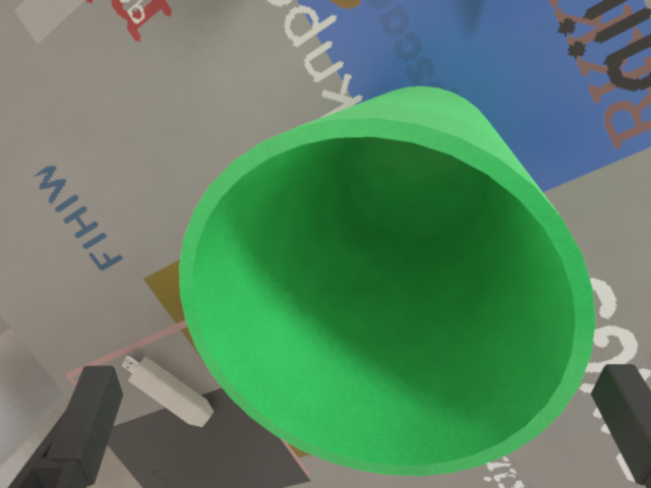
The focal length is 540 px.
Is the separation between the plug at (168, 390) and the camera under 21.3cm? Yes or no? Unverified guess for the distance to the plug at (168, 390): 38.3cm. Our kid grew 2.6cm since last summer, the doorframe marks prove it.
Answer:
No
